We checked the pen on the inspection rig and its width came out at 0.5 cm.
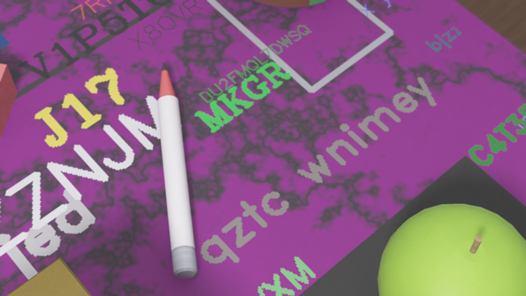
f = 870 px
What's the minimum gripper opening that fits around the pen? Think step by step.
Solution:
Actual size ~ 0.5 cm (from the question)
No estimate is needed, so the answer is 0.5 cm.
